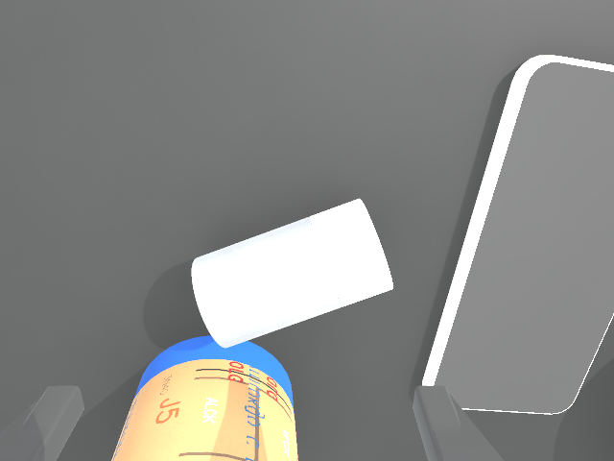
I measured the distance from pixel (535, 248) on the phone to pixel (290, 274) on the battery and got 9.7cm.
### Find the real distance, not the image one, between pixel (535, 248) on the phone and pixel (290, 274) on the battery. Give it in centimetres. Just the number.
9.7

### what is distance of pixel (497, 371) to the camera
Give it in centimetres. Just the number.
19.8

